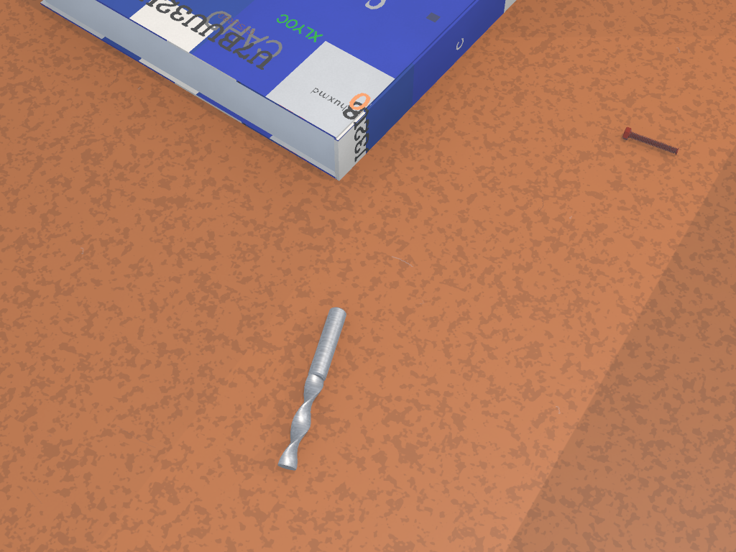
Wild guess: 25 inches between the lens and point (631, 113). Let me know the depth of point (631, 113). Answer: ~19.4 inches
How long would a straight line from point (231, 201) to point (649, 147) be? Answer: ~6.7 inches
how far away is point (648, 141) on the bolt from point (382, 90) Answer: ~4.4 inches
